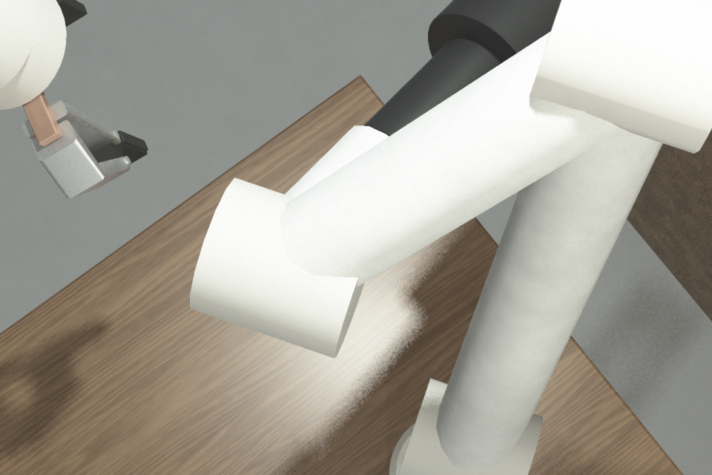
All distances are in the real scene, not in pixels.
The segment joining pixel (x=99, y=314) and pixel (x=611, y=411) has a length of 0.348 m.
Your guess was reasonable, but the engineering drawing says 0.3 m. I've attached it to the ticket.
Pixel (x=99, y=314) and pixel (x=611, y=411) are 0.3 m apart.
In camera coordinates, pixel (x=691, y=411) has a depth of 1.588 m.
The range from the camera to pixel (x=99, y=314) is 0.93 m.
